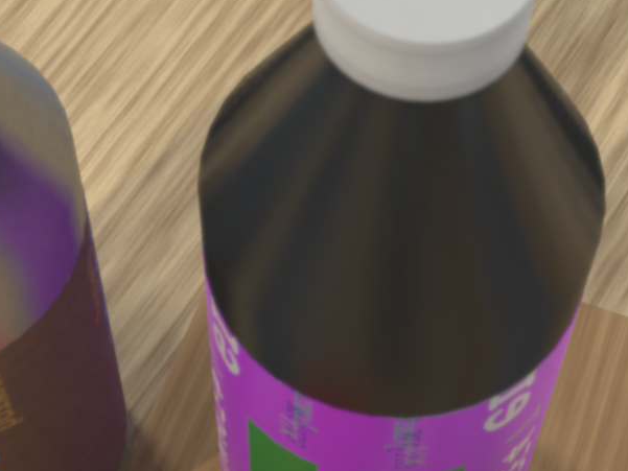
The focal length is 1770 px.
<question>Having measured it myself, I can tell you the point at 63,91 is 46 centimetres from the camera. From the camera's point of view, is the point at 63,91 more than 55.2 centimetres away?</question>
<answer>Nope.</answer>
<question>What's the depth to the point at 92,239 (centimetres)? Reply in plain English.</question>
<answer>The camera is separated from the point at 92,239 by 33 centimetres.</answer>
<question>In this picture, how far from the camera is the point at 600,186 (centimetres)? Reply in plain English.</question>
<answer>The distance between the lens and the point at 600,186 is 28.5 centimetres.</answer>
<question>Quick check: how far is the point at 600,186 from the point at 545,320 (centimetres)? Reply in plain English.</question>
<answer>A string stretched from the point at 600,186 to the point at 545,320 would measure 2.5 centimetres.</answer>
